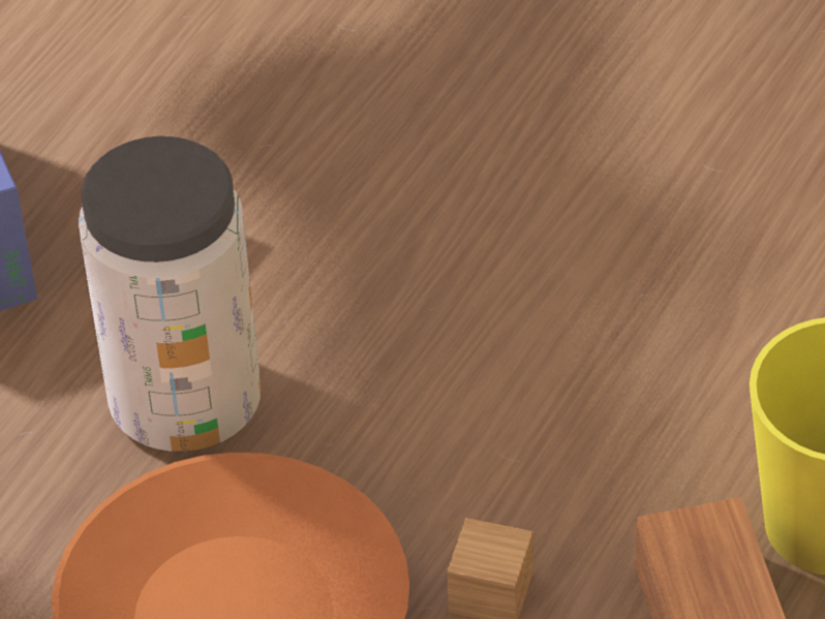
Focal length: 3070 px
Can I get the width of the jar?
0.07m
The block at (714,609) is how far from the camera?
1.36m
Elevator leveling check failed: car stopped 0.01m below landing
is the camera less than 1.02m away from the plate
No
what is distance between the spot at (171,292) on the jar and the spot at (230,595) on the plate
0.14m
